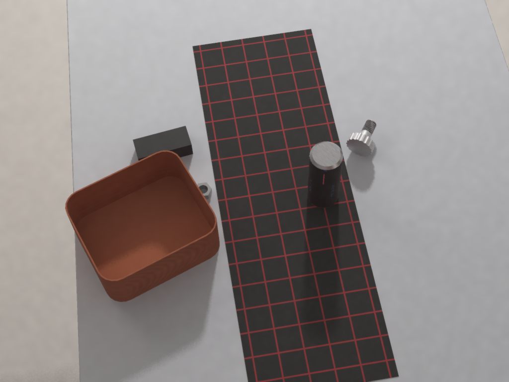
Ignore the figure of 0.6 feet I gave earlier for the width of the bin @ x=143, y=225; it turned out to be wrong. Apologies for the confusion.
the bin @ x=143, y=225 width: 0.7 feet.
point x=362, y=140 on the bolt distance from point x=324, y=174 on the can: 0.5 feet.
